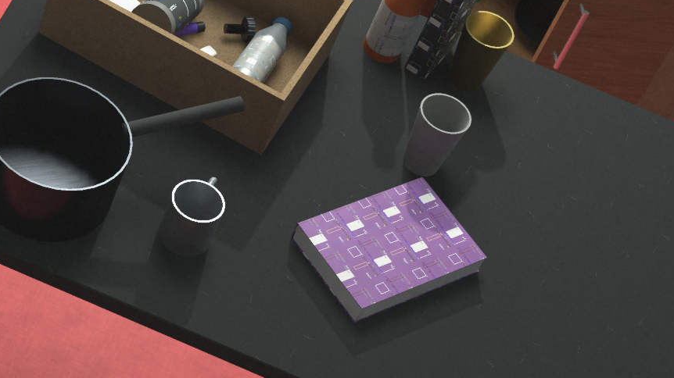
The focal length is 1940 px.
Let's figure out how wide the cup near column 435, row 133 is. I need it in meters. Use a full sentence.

The cup near column 435, row 133 measures 0.07m across.

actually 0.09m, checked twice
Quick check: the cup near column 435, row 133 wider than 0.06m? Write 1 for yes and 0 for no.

1

